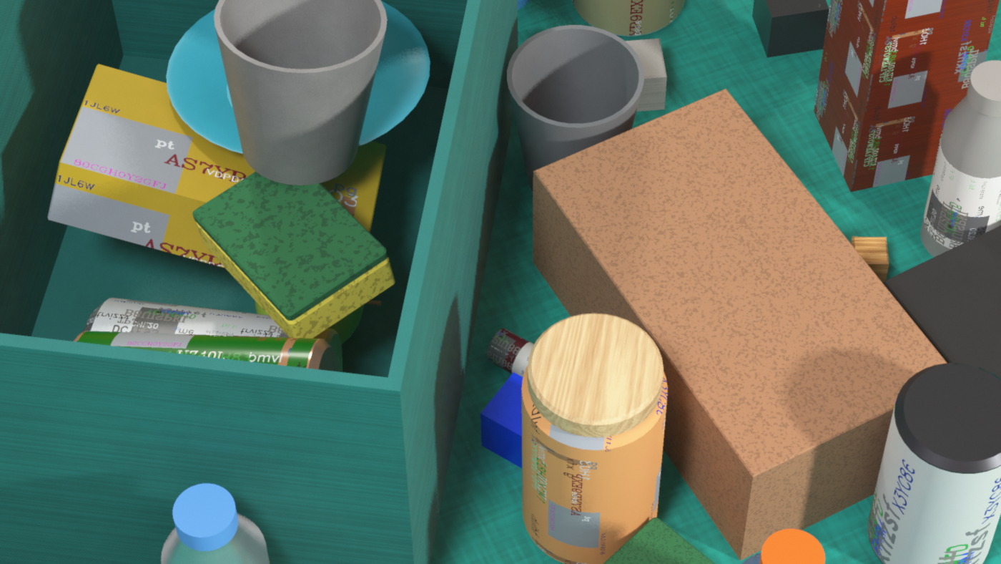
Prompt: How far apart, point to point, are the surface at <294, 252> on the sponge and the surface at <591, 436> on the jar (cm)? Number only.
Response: 18.5

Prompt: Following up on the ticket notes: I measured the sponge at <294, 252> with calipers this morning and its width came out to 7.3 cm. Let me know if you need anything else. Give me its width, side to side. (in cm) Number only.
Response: 7.3

